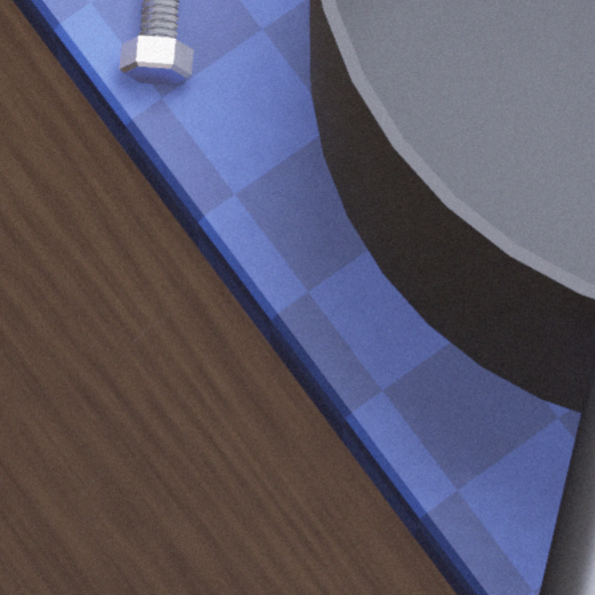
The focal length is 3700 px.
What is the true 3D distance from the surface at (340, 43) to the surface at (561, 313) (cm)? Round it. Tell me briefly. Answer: 8 cm or so.
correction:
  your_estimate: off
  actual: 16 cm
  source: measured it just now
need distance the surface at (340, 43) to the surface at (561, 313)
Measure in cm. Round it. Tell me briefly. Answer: You said it's 16 cm.
